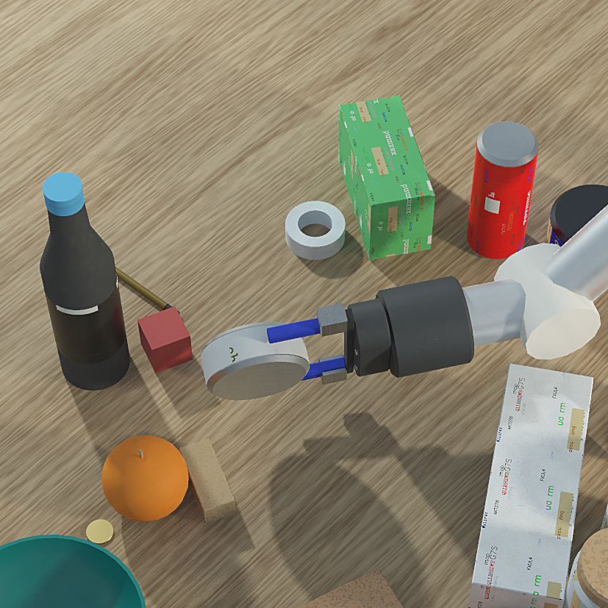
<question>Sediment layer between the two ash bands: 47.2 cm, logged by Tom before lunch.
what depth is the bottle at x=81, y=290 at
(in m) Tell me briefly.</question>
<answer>The distance from the camera to the bottle at x=81, y=290 is 1.29 m.</answer>
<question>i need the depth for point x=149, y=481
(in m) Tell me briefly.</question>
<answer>The camera is separated from point x=149, y=481 by 1.28 m.</answer>
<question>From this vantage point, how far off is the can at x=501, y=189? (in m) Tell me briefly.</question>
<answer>The distance between the lens and the can at x=501, y=189 is 1.4 m.</answer>
